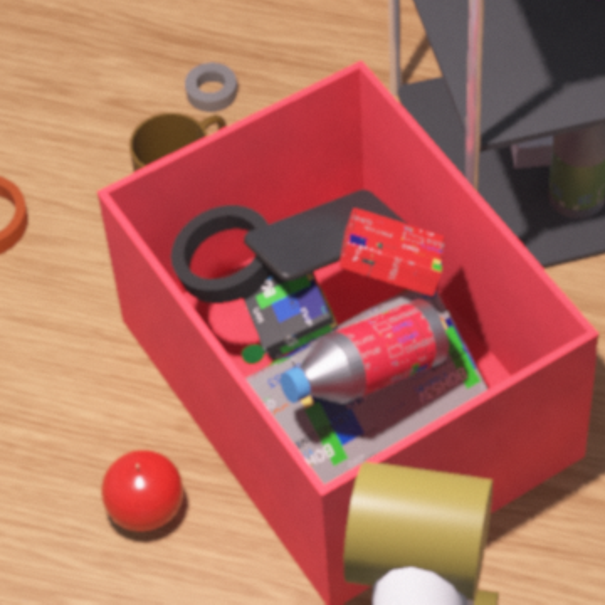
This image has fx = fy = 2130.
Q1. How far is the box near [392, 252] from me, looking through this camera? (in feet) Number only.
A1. 6.6

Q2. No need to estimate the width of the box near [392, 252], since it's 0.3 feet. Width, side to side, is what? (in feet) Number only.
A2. 0.3

